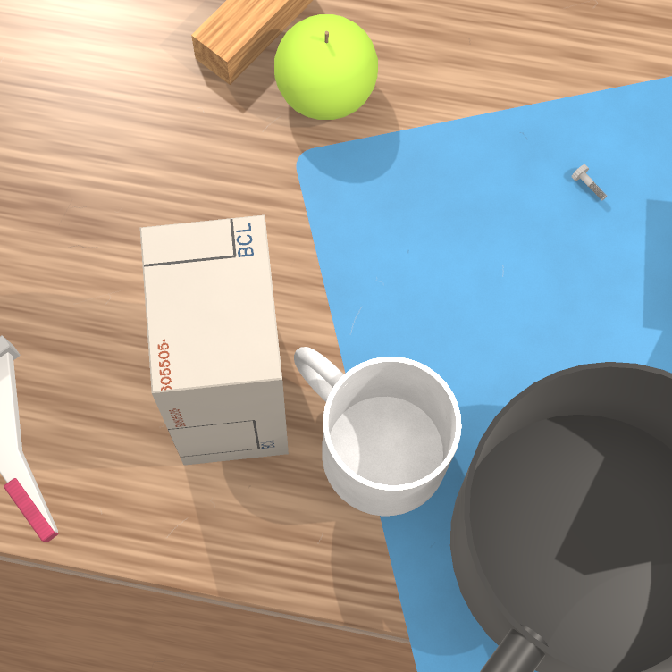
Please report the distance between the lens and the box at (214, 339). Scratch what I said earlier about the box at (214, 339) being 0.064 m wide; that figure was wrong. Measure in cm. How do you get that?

True size ≈ 6.4 cm
Edge pixels: (149, 347), (277, 334)
Apparent size = √((277 − 149)² + (347 − 334)²) = 129 px
Focal length ≈ 1240 px
Depth = focal length × true size / apparent size = 1240 × 6.4 / 129 = 61.5 cm
